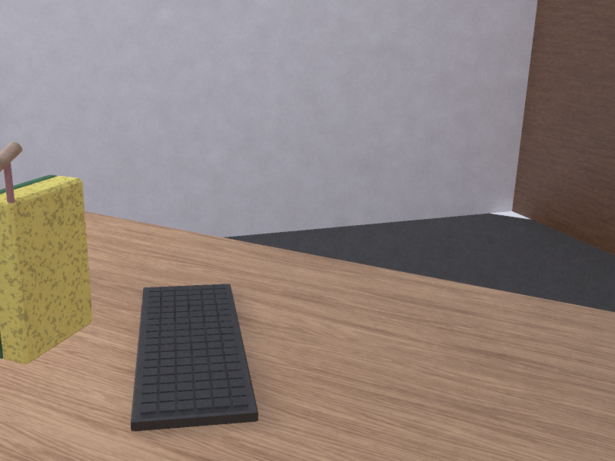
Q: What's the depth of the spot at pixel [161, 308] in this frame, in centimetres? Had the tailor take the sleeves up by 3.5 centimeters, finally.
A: Roughly 96.7 centimeters
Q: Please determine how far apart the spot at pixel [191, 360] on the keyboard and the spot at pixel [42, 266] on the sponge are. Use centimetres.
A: Roughly 44.8 centimeters
